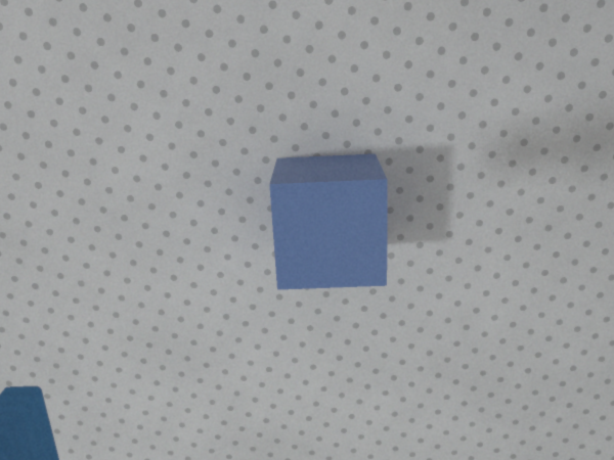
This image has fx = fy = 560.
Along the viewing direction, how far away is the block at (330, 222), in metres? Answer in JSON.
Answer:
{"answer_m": 0.219}
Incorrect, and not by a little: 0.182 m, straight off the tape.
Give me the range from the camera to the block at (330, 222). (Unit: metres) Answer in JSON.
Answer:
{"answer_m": 0.182}
